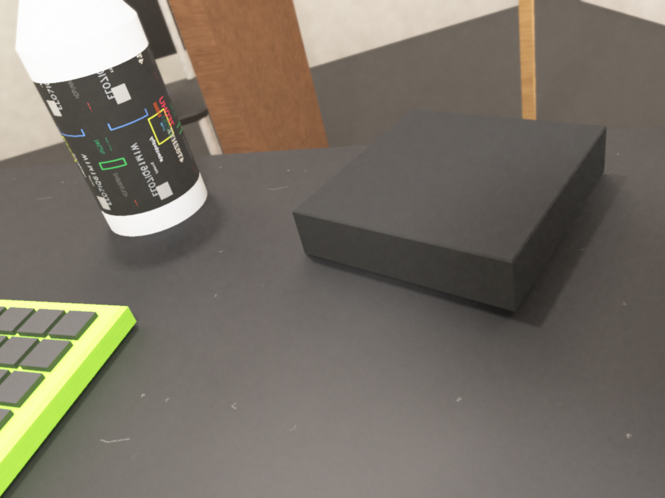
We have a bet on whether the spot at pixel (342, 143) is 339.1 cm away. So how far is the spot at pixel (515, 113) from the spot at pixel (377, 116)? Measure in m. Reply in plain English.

Just about 0.632 m.

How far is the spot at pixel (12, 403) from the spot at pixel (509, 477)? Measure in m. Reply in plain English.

Estimated: 0.195 m.

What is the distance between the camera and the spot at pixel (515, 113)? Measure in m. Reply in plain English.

About 2.486 m from the camera.

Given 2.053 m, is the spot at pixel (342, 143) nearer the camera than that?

no

